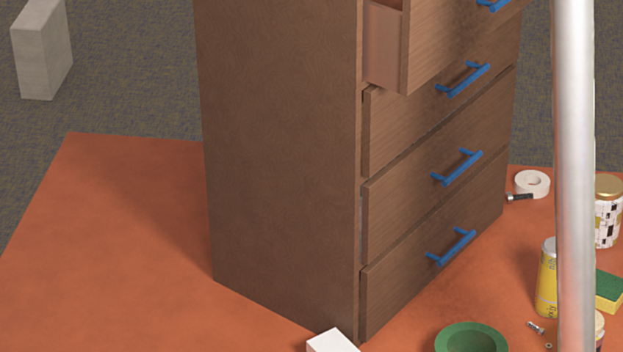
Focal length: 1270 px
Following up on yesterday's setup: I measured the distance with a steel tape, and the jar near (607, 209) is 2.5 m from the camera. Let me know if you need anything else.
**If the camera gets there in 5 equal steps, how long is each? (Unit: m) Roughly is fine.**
0.5 m

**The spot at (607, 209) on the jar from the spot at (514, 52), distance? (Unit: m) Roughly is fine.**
roughly 0.4 m

